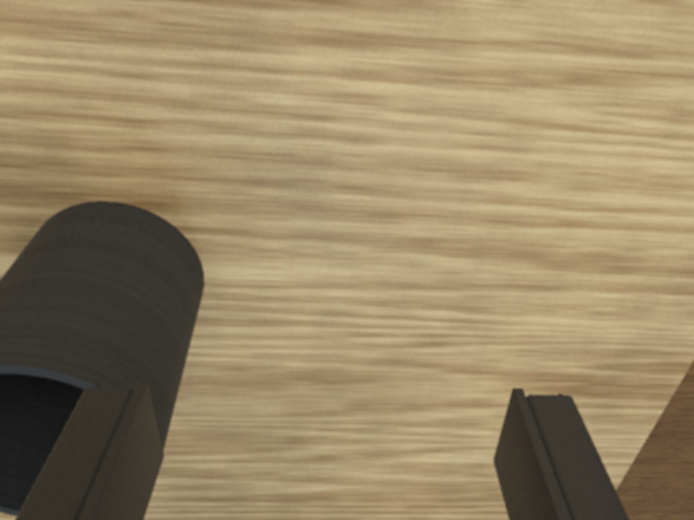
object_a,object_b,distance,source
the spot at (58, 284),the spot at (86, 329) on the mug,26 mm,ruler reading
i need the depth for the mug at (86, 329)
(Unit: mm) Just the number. 194
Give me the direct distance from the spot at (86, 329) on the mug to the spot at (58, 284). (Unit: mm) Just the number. 26
